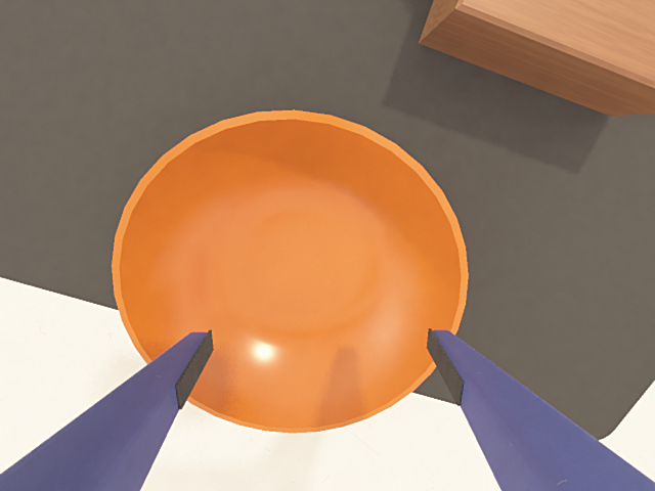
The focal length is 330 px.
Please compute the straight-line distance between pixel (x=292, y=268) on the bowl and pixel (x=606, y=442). 10 in
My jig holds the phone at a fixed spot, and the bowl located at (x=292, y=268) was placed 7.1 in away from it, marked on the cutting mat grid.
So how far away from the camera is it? 7.1 in
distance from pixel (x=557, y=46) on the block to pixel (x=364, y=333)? 5.9 in
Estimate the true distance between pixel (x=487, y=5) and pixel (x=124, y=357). 9.8 in
